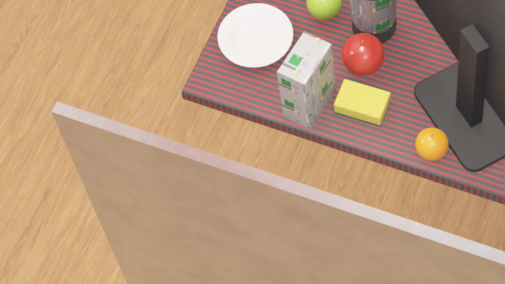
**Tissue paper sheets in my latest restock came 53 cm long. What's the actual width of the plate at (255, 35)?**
15 cm

